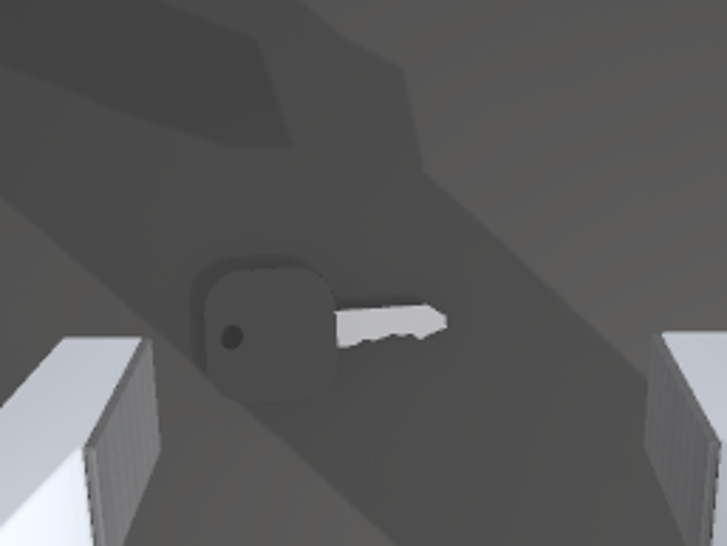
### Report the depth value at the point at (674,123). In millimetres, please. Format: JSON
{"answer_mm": 175}

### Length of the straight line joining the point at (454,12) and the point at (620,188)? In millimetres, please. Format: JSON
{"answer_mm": 44}

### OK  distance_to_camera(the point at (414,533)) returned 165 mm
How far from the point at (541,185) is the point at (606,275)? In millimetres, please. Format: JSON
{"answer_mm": 18}

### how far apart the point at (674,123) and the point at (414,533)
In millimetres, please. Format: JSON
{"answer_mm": 80}

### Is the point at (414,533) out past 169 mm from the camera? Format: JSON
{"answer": false}

